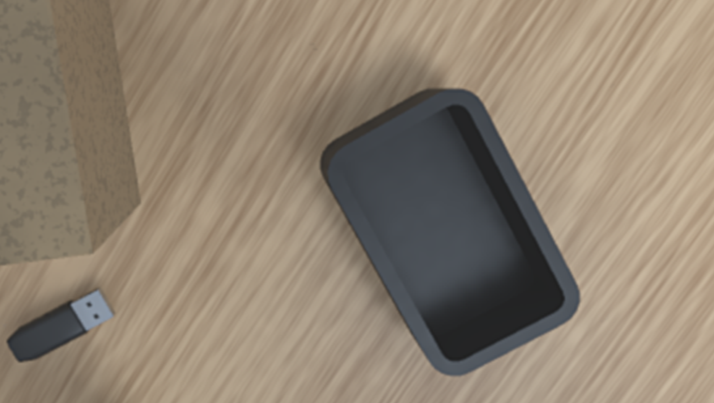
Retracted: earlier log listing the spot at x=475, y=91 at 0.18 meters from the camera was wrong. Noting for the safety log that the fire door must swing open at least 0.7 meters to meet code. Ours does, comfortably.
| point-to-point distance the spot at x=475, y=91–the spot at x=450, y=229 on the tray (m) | 0.05 |
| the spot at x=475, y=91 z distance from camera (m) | 0.25 |
